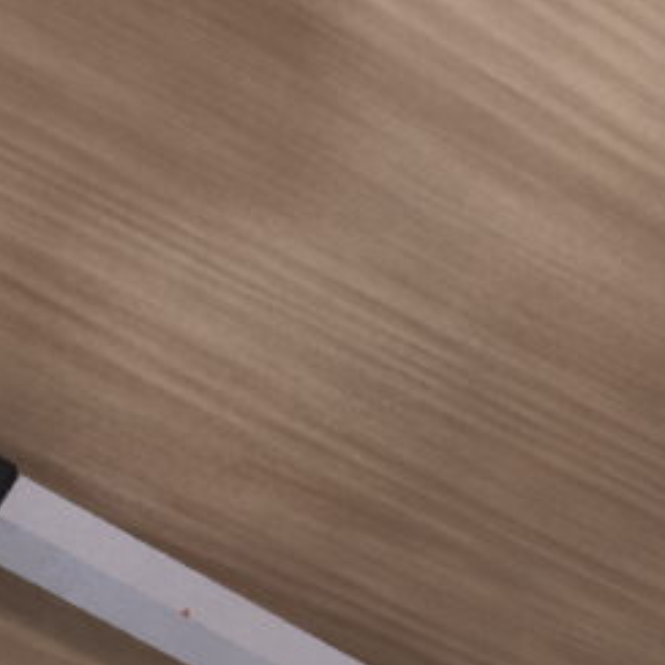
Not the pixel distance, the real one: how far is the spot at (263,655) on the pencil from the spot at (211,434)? roughly 0.025 metres
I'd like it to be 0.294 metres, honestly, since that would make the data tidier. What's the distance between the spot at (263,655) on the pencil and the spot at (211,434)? roughly 0.025 metres
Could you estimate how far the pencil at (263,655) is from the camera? roughly 0.126 metres
